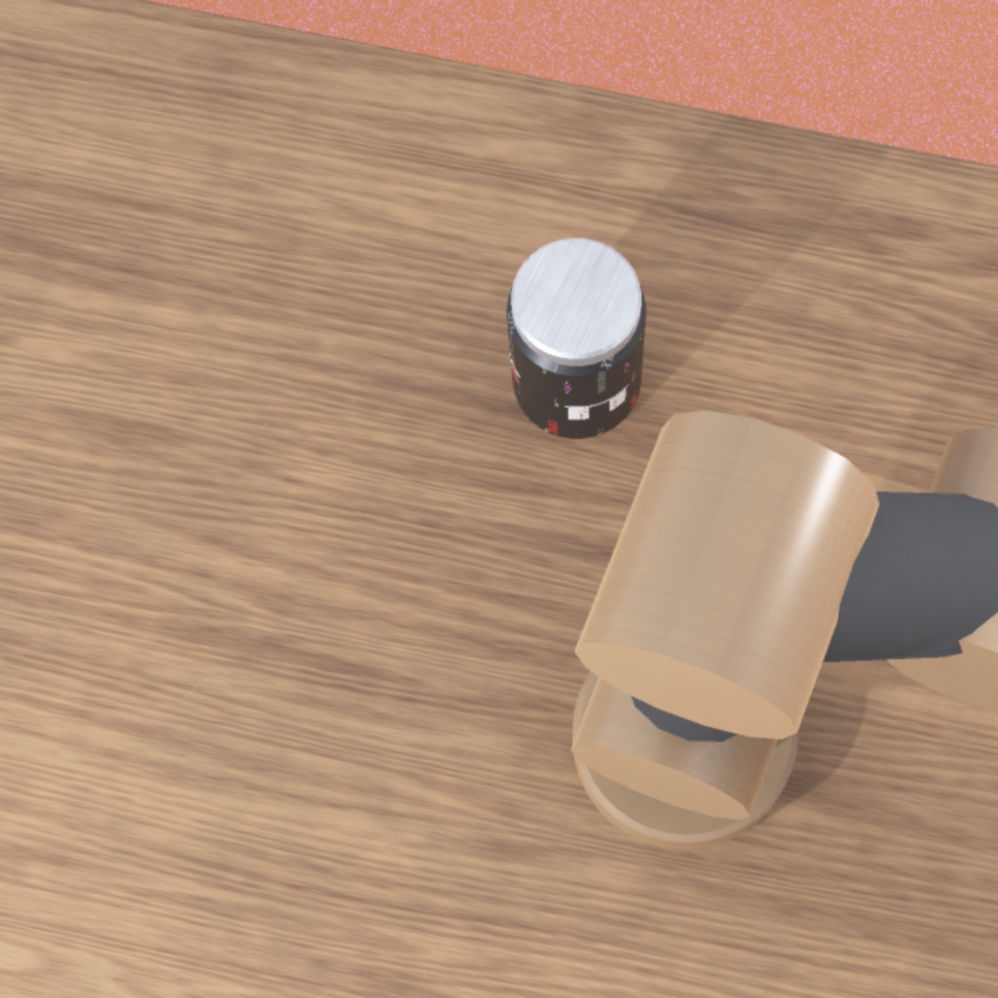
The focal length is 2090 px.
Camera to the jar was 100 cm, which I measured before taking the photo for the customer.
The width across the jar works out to 6.5 cm.
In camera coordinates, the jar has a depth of 100 cm.
